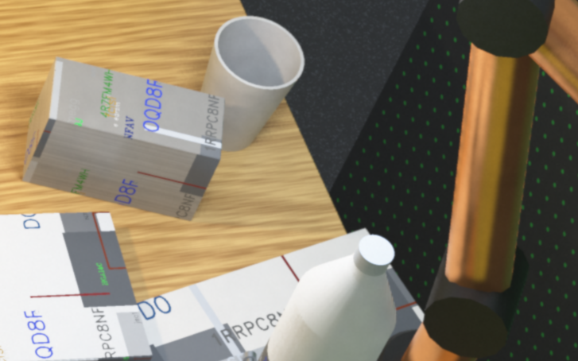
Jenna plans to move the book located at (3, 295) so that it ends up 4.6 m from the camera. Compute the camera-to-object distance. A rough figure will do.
About 3.7 m.
